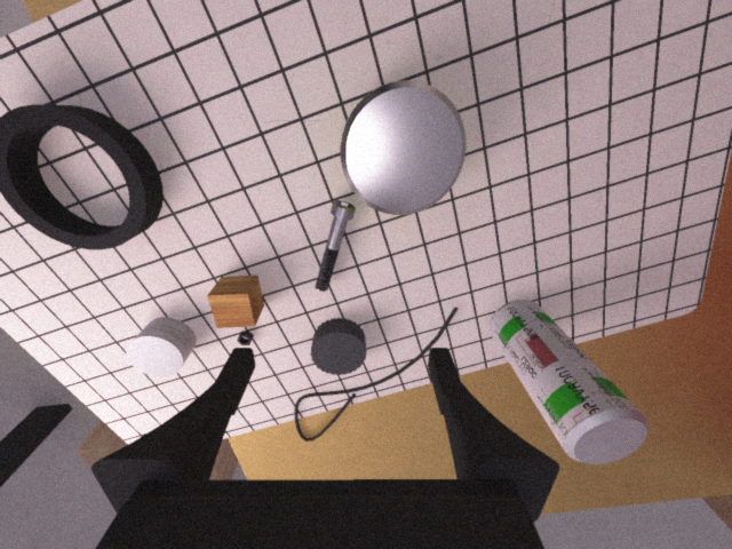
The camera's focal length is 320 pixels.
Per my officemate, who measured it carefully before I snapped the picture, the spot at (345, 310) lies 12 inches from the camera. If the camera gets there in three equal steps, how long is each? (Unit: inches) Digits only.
4
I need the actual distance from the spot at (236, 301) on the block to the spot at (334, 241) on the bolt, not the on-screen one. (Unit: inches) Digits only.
3.7
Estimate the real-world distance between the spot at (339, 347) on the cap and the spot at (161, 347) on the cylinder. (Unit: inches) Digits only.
6.1
